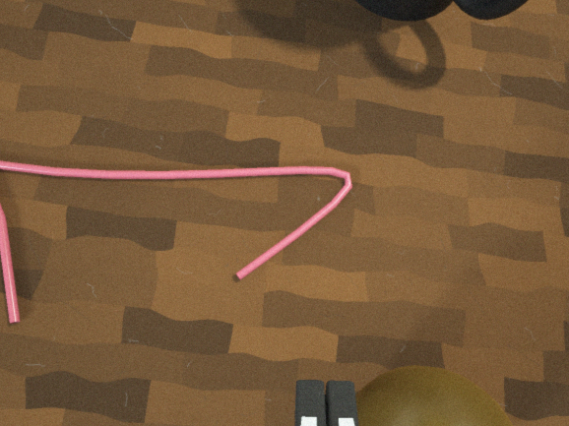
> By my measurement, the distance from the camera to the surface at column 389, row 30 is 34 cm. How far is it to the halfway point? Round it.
17 cm.
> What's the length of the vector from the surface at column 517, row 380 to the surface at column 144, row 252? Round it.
24 cm.
